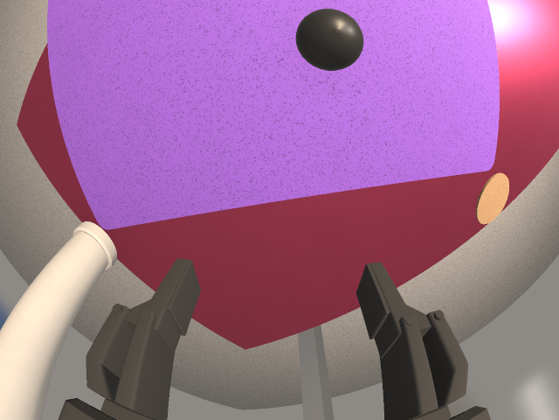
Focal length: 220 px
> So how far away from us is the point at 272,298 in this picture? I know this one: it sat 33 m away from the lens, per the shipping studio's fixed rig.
I think there's been a mix-up: it looks like 33.1 centimetres, not 33 m.
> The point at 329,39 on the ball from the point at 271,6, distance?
8.6 centimetres
